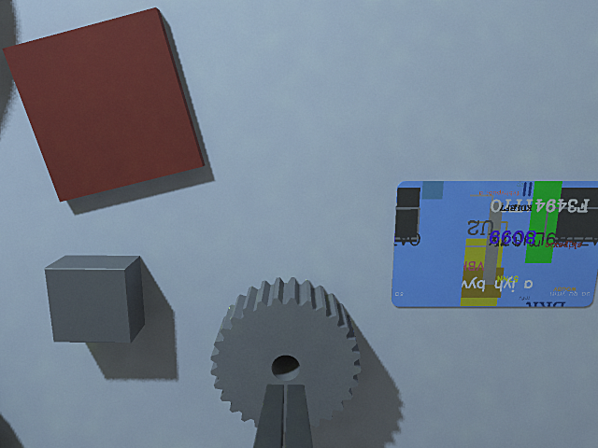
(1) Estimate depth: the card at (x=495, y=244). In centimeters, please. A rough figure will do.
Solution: 19 cm
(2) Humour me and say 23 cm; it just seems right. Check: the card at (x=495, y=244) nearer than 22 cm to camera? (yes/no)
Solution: yes
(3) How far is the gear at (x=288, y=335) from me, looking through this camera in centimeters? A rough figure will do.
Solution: 17 cm
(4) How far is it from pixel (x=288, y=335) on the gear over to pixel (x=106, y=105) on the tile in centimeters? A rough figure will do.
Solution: 11 cm
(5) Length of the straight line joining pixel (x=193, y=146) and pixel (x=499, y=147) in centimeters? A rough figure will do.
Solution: 12 cm
